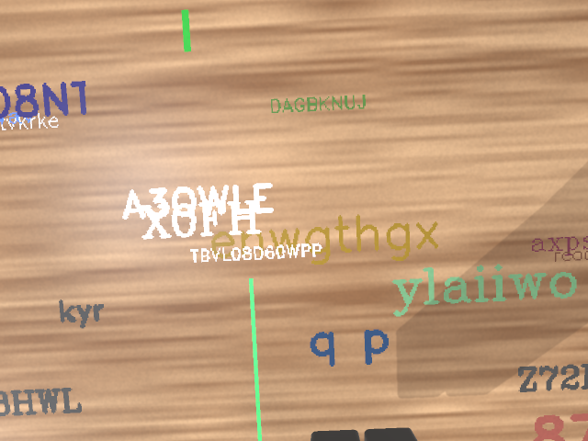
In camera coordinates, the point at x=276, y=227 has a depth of 12 cm.
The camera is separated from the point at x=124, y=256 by 12 cm.
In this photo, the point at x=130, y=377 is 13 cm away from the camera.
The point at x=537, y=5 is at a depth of 12 cm.
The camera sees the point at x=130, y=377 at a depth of 13 cm.
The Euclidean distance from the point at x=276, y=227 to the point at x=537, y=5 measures 7 cm.
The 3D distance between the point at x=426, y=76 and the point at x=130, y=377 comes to 10 cm.
